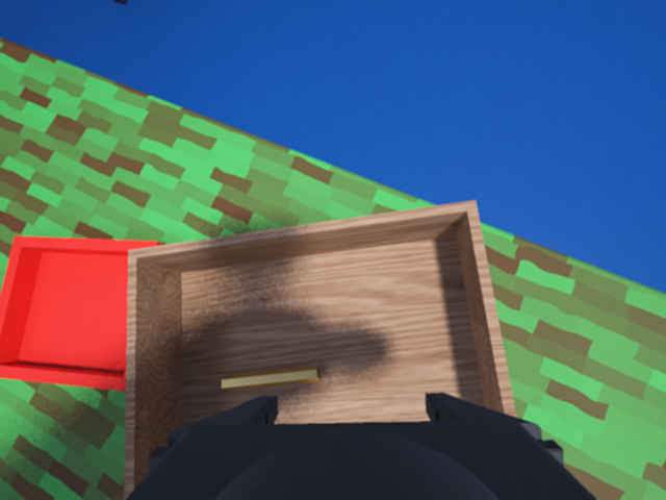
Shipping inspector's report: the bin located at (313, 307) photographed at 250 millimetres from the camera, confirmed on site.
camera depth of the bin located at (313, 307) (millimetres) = 250
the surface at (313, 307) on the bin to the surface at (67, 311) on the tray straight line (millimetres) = 161
